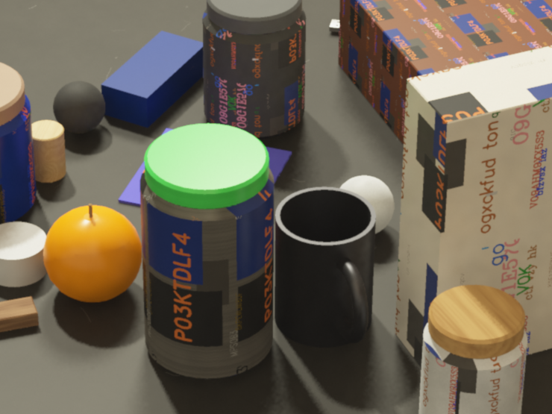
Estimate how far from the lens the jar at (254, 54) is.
About 1.68 m
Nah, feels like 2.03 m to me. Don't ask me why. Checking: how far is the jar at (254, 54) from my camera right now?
About 1.68 m
